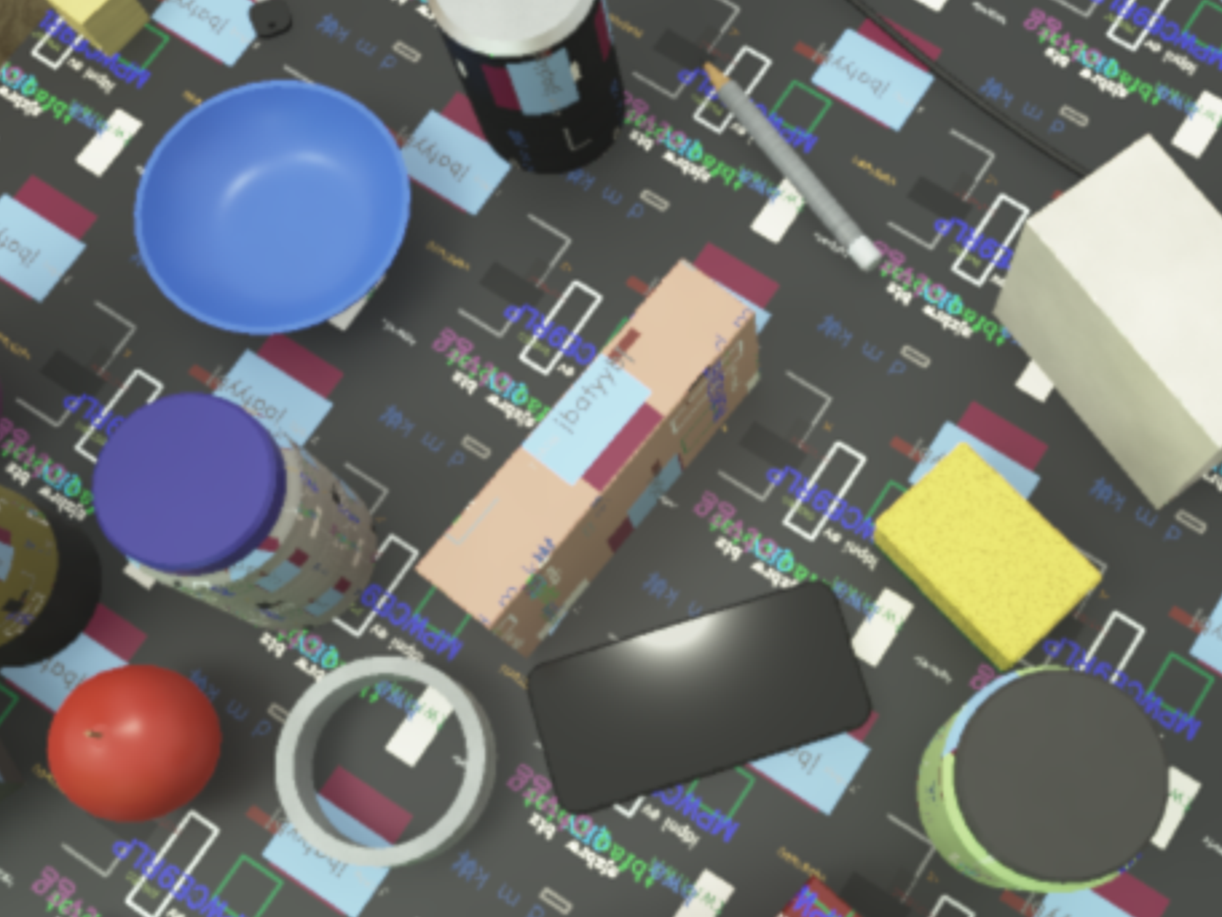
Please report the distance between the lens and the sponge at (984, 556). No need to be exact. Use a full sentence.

The distance between the lens and the sponge at (984, 556) is 60 cm.

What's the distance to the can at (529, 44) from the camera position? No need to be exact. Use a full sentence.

The scene depth at the can at (529, 44) is 57 cm.

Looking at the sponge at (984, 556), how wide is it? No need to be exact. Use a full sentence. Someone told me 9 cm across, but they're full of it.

The span of the sponge at (984, 556) from edge to edge is 8 cm.

